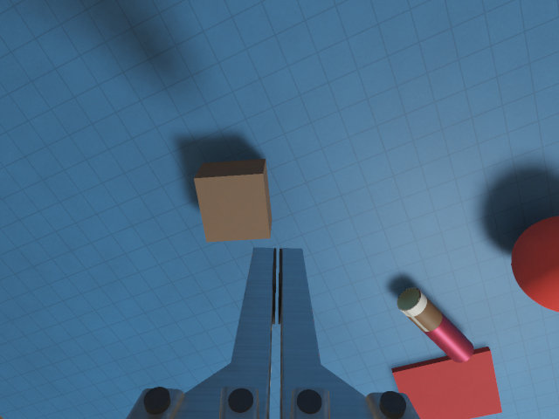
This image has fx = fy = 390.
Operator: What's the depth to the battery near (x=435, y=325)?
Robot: approximately 20.1 cm
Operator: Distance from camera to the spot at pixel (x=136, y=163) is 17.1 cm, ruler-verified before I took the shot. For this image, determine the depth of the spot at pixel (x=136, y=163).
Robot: 17.1 cm
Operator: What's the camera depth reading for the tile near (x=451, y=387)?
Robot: approximately 22.5 cm
